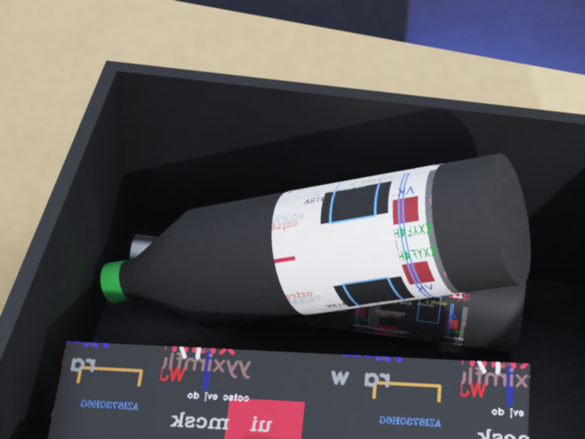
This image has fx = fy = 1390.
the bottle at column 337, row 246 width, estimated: 3 inches.
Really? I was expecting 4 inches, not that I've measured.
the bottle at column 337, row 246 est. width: 3 inches.
